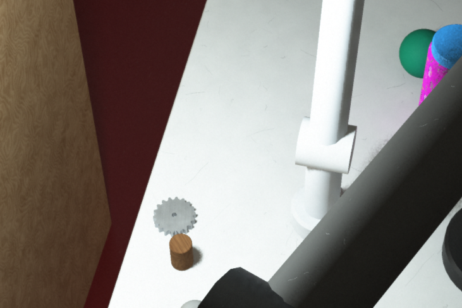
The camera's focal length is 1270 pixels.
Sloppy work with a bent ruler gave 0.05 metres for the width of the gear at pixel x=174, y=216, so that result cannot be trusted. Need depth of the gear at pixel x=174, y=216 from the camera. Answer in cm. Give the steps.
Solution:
Actual size ≈ 5.1 cm
Opposite edges: (153, 220), (194, 211)
Size in pixels = √((194 - 153)² + (220 - 211)²) = 42 px
Distance = focal length · actual size / size in pixels = 1270 · 5.1 / 42 = 154.2 cm
